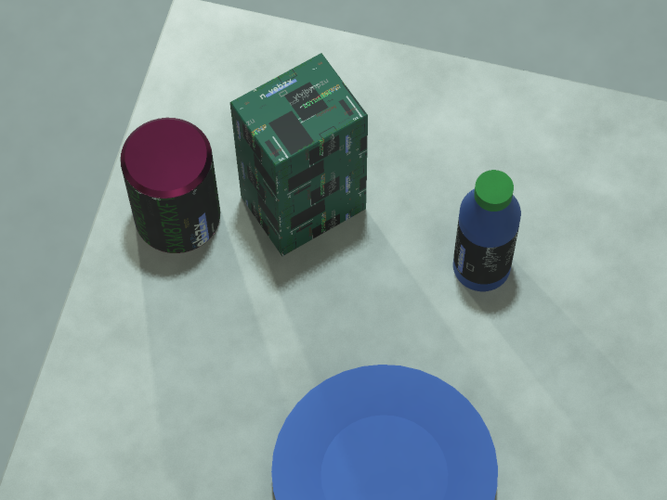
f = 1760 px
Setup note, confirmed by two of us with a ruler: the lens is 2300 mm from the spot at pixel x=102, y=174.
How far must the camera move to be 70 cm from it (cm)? 160 cm
